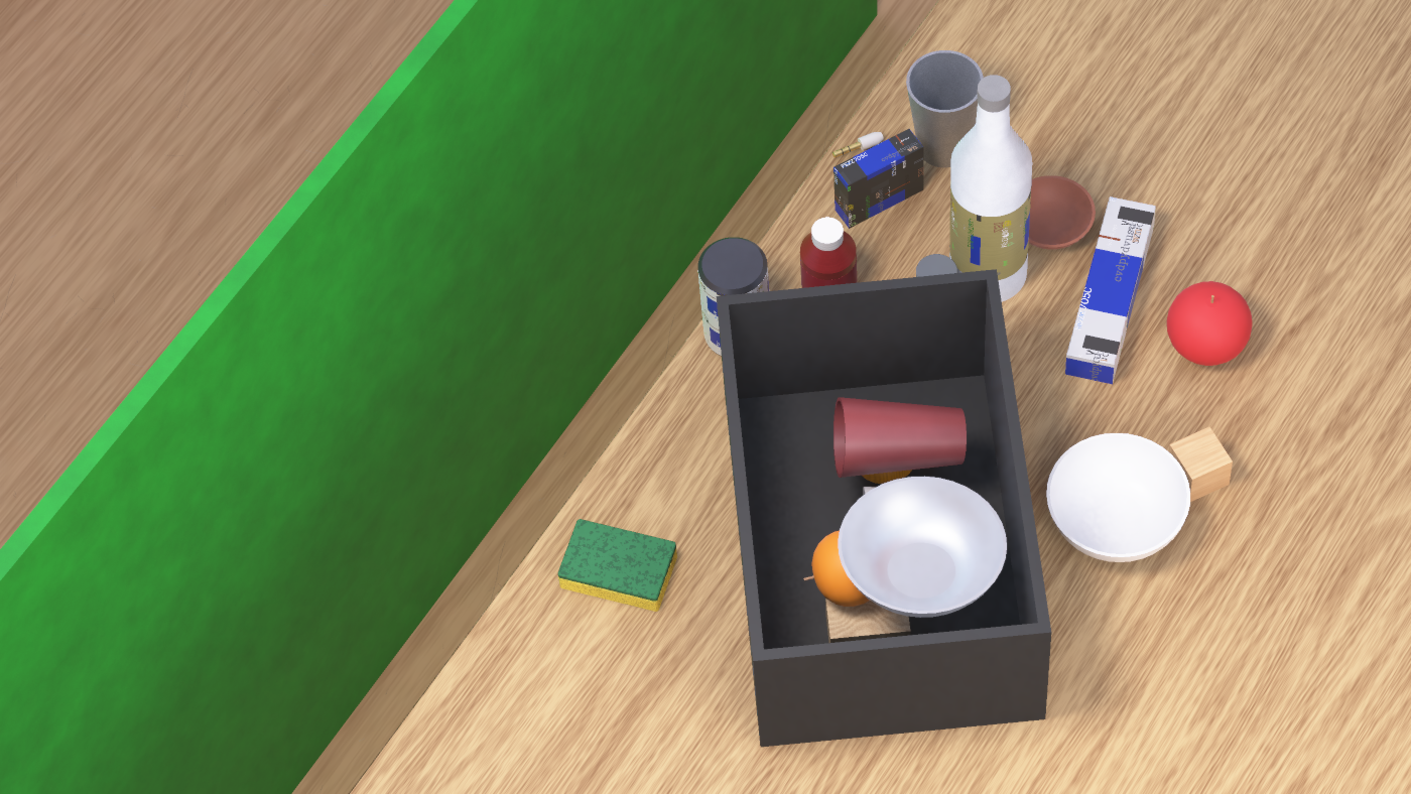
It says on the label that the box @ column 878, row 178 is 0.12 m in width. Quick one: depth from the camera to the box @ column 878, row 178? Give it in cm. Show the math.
True span = 12.0 cm (given)
Edge pixels: (834, 201), (922, 156)
Apparent span = √((922 - 834)² + (201 - 156)²) = 99 px
Focal length ≈ 3550 px
Depth = focal length × true span / apparent span = 3550 × 12.0 / 99 = 430.3 cm
